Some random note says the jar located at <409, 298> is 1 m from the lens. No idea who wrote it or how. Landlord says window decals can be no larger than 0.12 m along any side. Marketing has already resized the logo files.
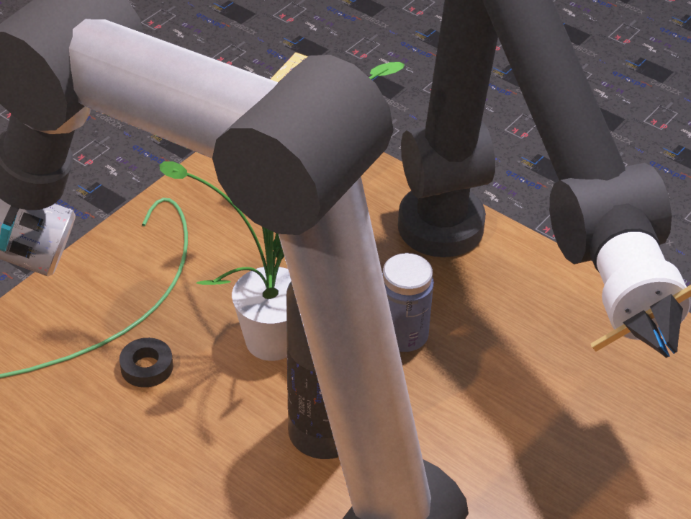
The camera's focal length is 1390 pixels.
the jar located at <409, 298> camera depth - 1.66 m.
